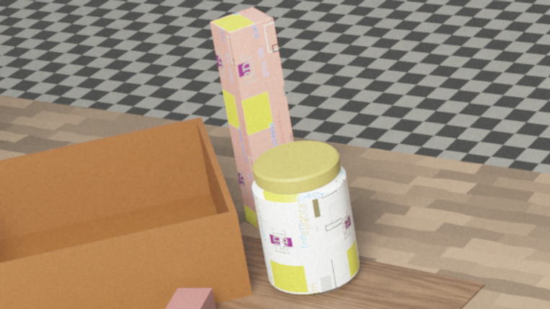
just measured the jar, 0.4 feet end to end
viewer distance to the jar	4.5 feet
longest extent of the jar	0.4 feet
